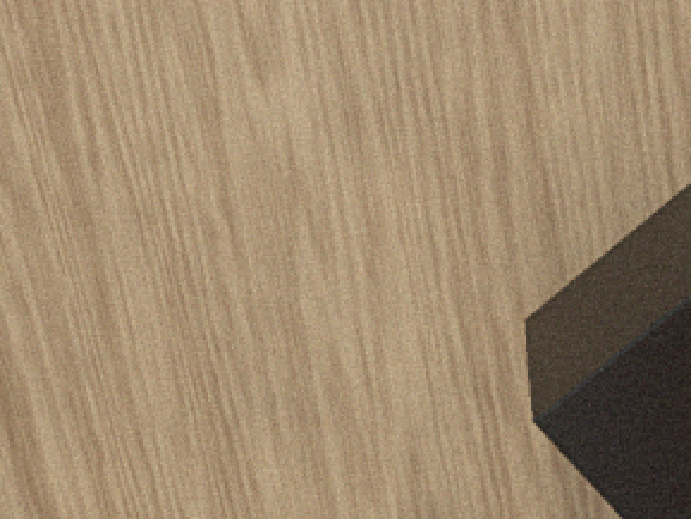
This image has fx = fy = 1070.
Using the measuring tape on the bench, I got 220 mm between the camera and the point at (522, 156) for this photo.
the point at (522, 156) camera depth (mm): 220
